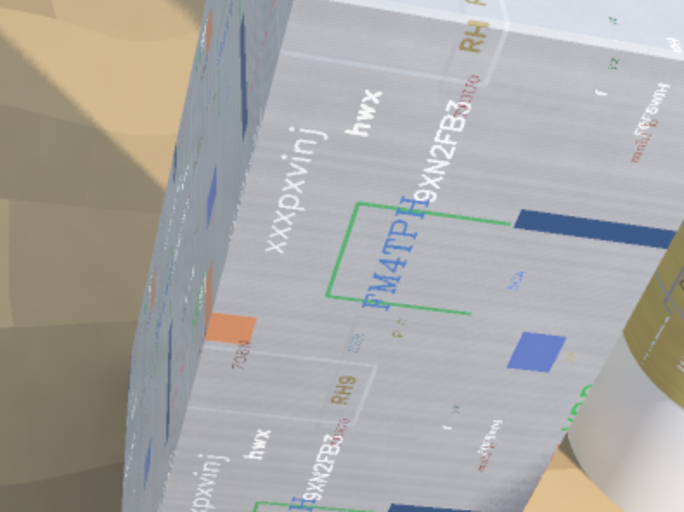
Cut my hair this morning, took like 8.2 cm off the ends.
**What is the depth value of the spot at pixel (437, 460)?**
23.8 cm.

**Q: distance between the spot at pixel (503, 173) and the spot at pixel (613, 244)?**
2.3 cm.

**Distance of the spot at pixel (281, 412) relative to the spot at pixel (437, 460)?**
3 cm.

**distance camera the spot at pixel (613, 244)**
20.5 cm.

